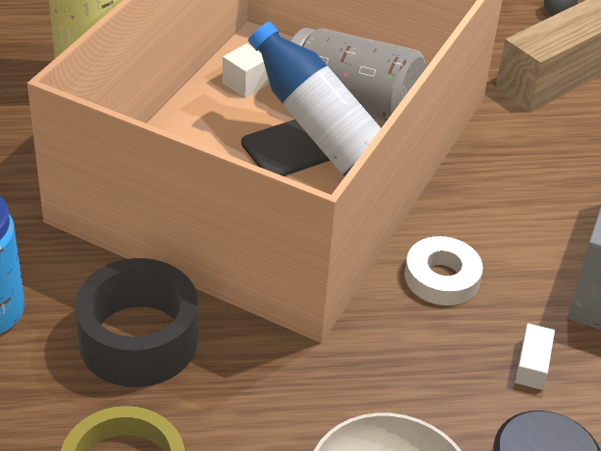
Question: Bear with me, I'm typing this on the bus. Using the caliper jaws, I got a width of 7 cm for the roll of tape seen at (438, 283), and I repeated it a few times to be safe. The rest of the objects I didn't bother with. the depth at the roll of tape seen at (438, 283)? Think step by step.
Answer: Physical size = 7.0 cm (given)
Opposite edges: (406, 263), (481, 278)
Size in the image = sqrt((481 - 406)^2 + (278 - 263)^2) = 76 px
Focal length ≈ 1220 px
Distance from the camera = focal length * physical size / size in the image = 1220 * 7.0 / 76 = 112.4 cm
